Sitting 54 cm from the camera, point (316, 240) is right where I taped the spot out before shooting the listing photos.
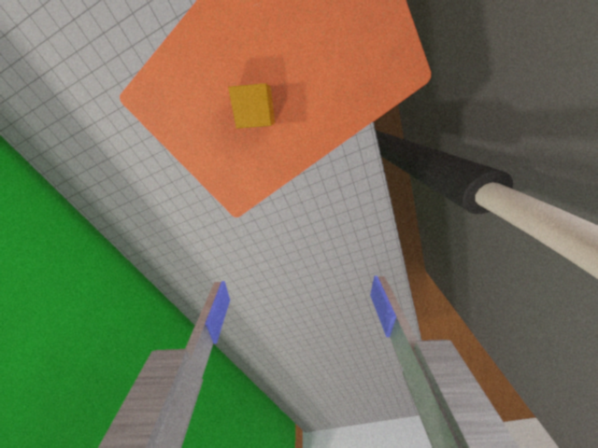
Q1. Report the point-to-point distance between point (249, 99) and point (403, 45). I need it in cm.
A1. 26.8 cm

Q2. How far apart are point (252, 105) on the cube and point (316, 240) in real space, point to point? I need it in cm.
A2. 32.8 cm

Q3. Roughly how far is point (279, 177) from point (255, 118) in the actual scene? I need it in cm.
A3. 13.7 cm

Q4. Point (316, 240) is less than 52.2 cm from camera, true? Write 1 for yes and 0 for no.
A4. 0

